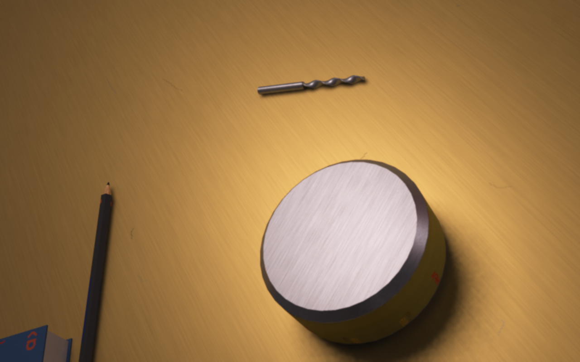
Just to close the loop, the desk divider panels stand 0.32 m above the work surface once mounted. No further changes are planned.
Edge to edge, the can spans 0.08 m.
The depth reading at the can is 0.34 m.
